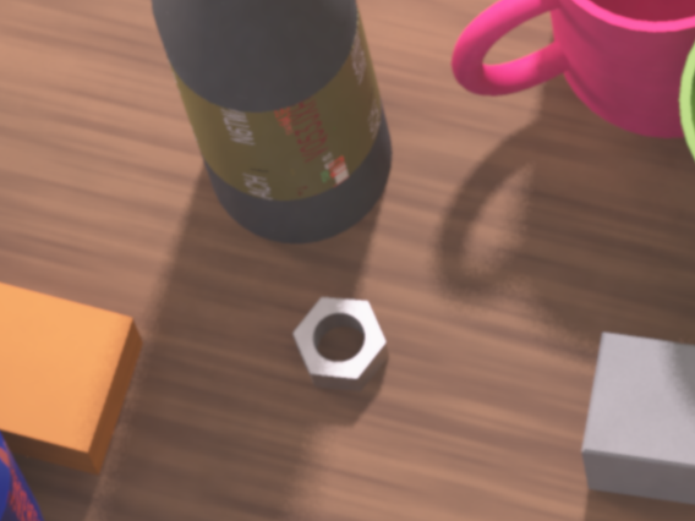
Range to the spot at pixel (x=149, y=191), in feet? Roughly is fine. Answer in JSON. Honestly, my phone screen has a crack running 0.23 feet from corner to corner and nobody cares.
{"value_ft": 5}

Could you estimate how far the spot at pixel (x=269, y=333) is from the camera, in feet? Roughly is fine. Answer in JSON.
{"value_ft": 5}

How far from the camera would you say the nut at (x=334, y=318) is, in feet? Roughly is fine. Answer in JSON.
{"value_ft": 5}

